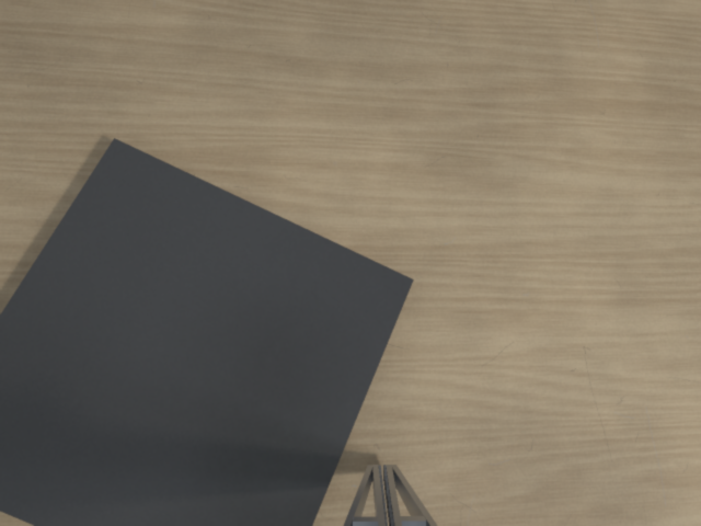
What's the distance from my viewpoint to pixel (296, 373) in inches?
5.6 inches
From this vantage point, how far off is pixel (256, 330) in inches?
5.6 inches
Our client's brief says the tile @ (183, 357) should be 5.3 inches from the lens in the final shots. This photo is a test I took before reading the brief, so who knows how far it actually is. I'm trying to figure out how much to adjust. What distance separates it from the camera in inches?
5.4 inches
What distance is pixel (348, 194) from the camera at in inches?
6.3 inches
